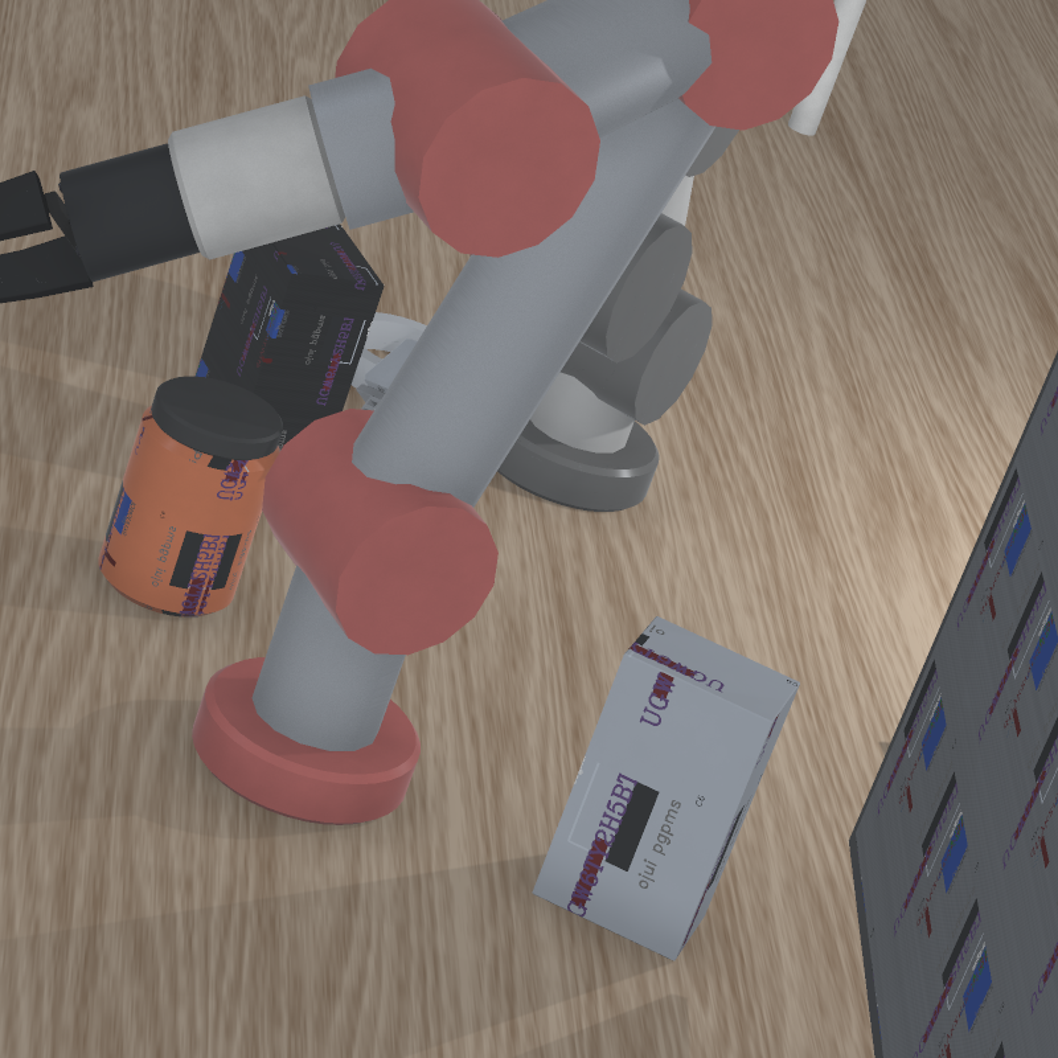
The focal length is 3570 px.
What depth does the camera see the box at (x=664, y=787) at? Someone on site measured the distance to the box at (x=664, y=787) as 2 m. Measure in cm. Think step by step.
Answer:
Distance: about 200.0 cm (your figure)
No estimate is needed, so the answer is 200.0 cm.
